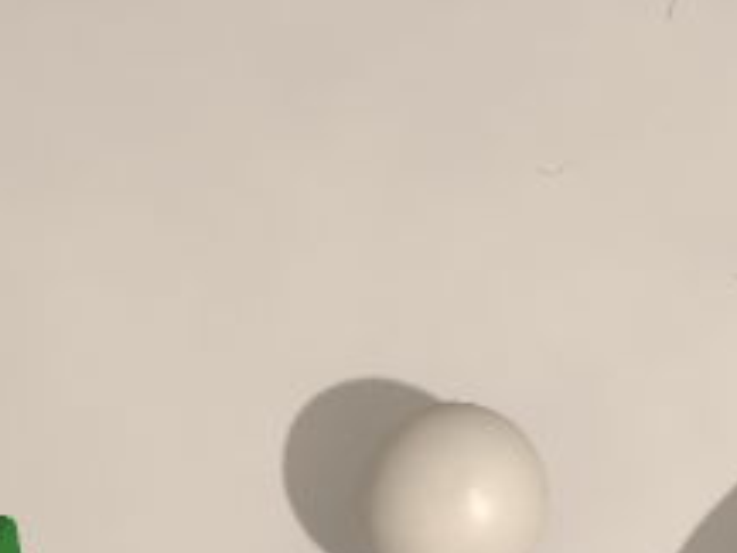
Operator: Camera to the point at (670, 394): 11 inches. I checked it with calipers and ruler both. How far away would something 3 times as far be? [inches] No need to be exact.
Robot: 33 inches
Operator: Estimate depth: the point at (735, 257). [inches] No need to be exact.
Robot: 11 inches
